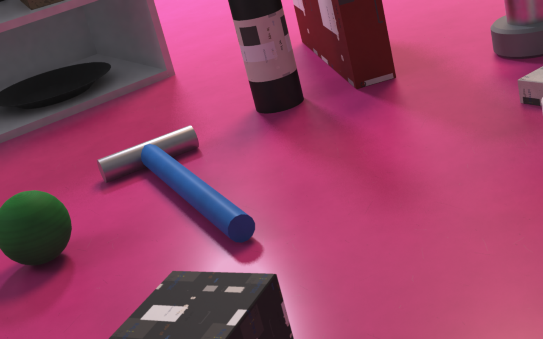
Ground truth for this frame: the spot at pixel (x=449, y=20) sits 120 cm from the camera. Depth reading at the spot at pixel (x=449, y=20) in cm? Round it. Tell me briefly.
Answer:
Depth: 120 cm.
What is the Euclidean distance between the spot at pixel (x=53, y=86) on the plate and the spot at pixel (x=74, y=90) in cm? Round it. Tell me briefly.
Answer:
13 cm
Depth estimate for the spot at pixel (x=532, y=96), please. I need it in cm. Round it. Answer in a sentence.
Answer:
That's 83 cm.
